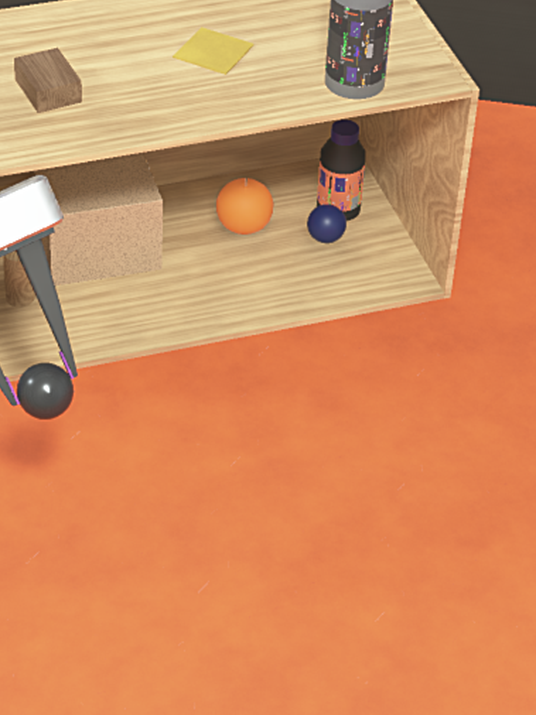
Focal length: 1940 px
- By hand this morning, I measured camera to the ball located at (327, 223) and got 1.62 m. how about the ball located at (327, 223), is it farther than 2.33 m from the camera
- no
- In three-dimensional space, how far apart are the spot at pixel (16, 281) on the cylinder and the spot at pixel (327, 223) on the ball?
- 0.27 m
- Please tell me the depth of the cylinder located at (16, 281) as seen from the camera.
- 1.55 m
